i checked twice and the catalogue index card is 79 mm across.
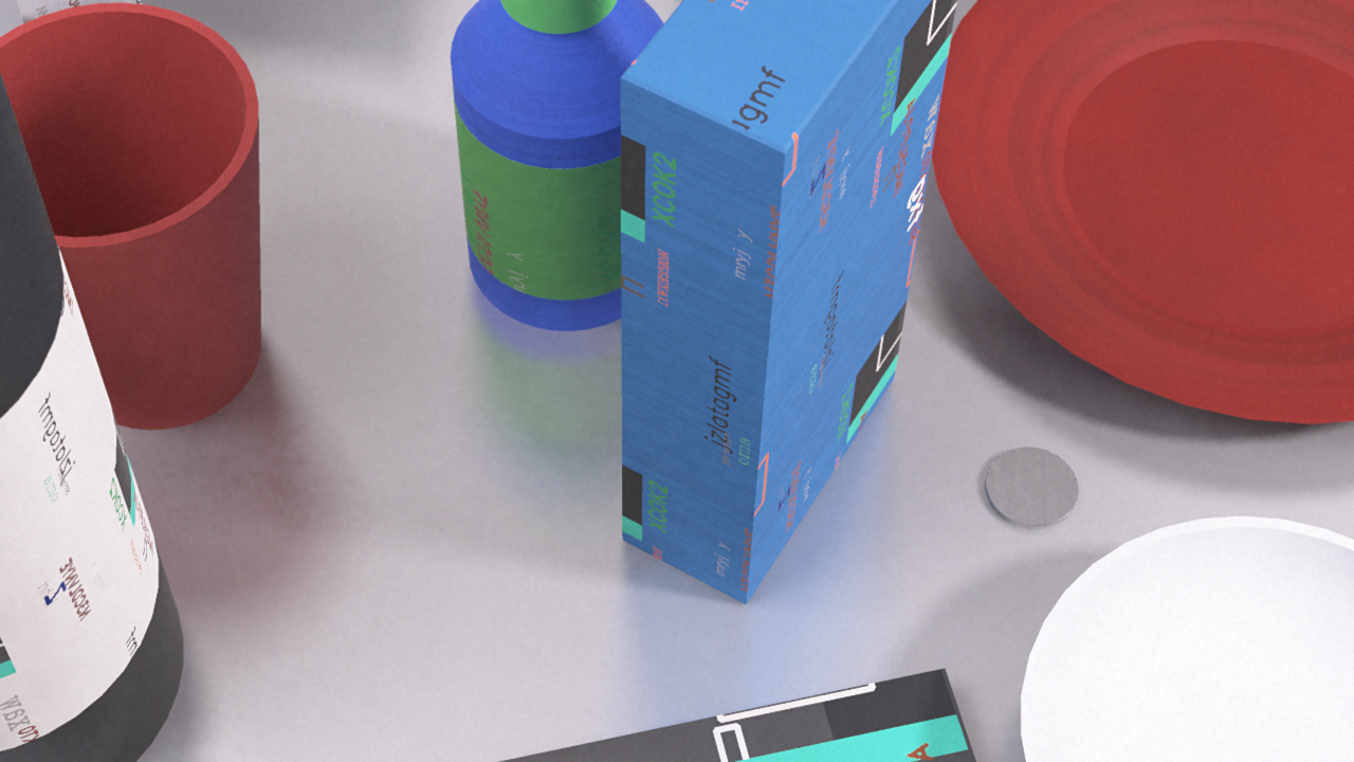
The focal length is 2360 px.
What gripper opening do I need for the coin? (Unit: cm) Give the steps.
Depth ≈ 63.3 cm
Edges: (987, 473), (1075, 502)
Size in pixels = √((1075 − 987)² + (502 − 473)²) = 93 px
Physical size = depth × size in pixels / focal length = 63.3 × 93 / 2360 = 2.5 cm
